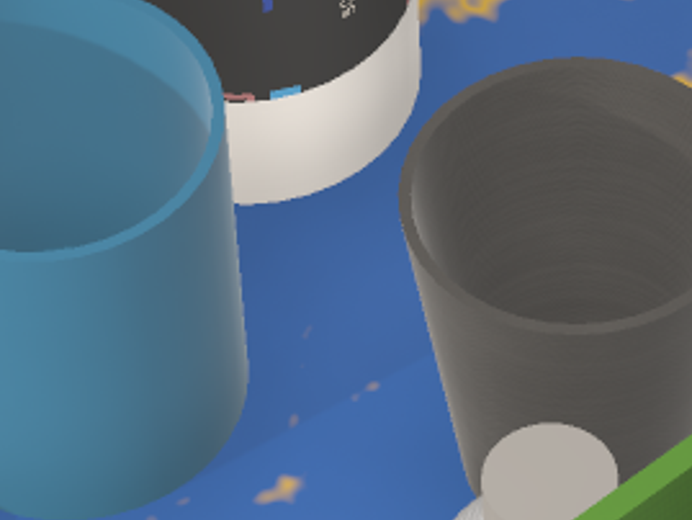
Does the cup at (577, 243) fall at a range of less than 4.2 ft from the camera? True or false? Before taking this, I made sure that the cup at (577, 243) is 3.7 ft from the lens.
true
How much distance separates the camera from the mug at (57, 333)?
3.6 ft
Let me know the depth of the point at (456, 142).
3.6 ft
